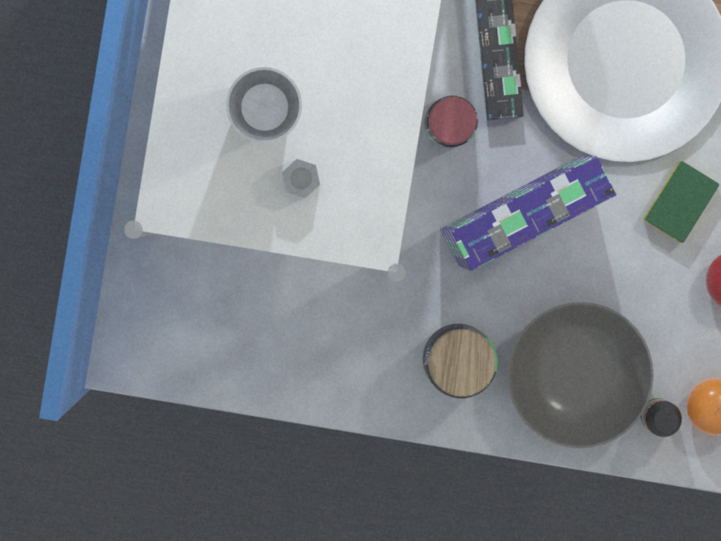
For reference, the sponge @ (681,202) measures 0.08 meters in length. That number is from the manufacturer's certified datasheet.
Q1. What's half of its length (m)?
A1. 0.04 meters

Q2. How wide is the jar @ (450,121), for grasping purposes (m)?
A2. approx. 0.06 meters

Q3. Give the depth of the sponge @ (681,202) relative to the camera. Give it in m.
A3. approx. 3.61 meters

